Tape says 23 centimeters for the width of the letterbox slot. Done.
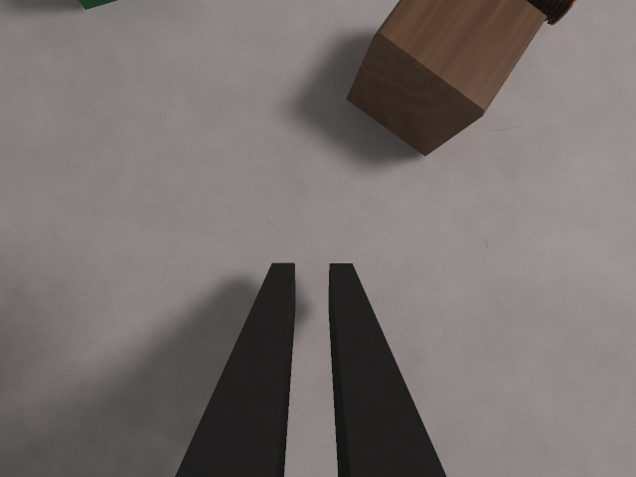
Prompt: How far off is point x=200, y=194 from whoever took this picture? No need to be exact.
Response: Somewhere near 10 centimeters.

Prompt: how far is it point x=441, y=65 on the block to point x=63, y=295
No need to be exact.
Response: Straight line: 12 centimeters.

